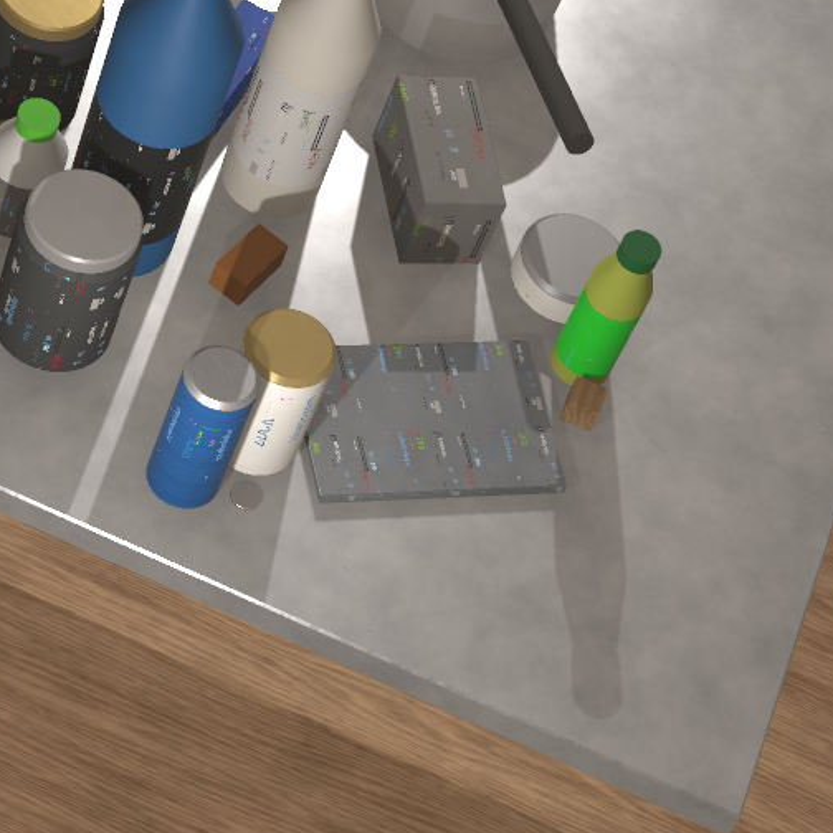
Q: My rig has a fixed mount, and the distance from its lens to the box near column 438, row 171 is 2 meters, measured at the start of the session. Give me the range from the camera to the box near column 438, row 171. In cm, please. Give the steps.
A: Distance ≈ 200.0 cm (your figure)
Answer: 200.0 cm
